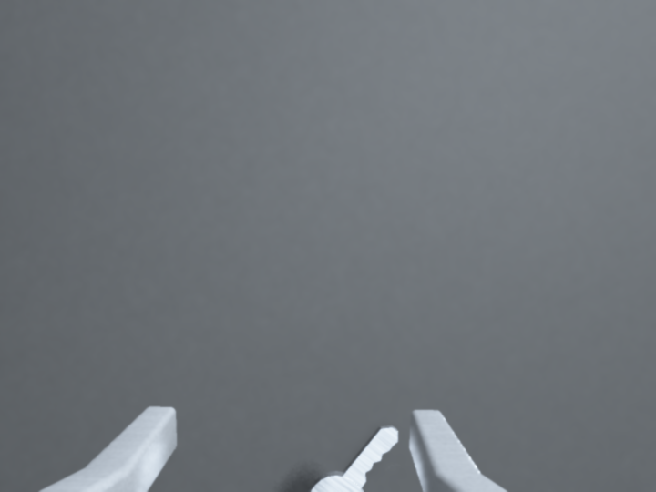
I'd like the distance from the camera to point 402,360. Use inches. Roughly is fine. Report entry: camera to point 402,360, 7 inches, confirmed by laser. 7 inches
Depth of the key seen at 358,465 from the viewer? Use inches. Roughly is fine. 7 inches
